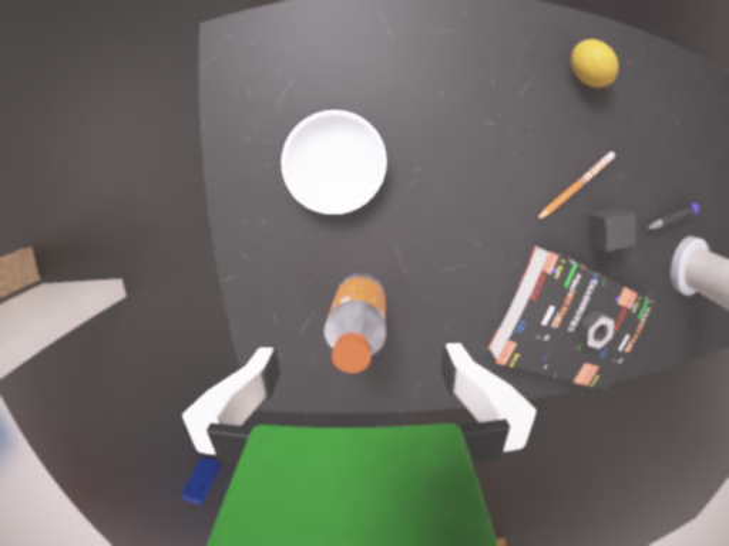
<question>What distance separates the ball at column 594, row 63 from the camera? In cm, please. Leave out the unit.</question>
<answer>23.7</answer>
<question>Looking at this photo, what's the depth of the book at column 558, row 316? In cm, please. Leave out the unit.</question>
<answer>33.8</answer>
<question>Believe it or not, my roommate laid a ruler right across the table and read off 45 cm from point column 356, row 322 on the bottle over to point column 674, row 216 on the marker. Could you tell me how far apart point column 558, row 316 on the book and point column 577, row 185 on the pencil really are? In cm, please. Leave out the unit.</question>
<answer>15.4</answer>
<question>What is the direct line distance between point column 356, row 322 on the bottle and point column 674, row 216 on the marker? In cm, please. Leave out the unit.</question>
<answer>45</answer>
